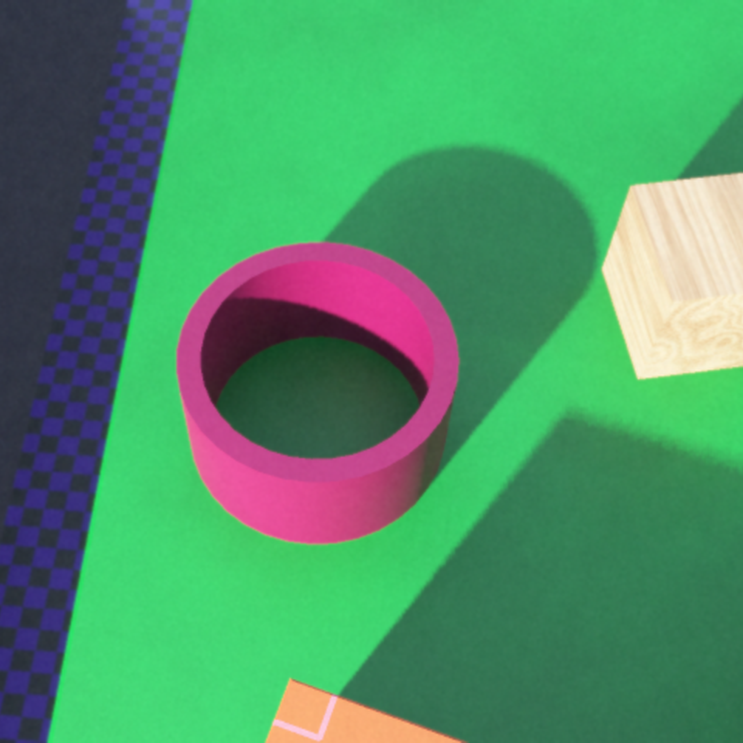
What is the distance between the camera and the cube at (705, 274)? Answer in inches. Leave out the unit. 15.7
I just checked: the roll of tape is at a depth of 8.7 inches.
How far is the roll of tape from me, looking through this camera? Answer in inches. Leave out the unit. 8.7
